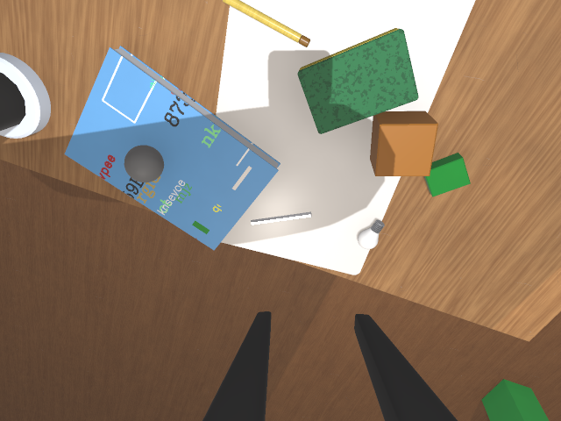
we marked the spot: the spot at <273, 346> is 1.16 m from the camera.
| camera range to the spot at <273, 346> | 1.16 m |
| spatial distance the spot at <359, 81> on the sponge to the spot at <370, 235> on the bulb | 0.14 m |
